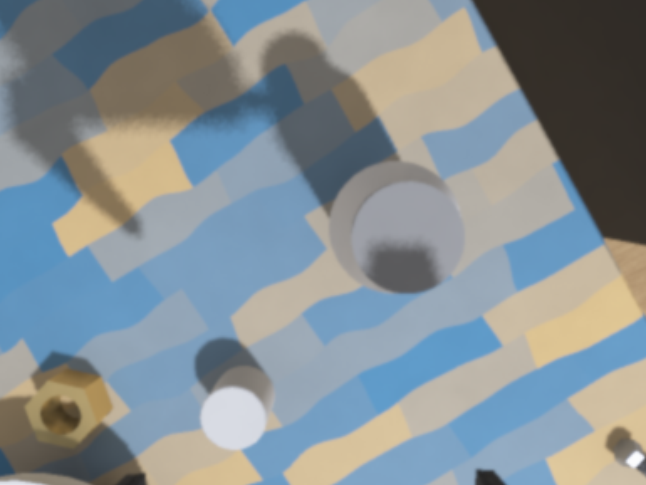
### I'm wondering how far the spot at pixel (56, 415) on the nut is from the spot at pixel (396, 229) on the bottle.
0.224 meters

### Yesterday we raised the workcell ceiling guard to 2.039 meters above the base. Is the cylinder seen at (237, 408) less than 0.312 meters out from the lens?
Yes

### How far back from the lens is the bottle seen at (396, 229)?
0.126 meters

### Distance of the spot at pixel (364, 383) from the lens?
0.251 meters

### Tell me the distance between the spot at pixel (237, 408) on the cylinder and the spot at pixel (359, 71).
0.172 meters

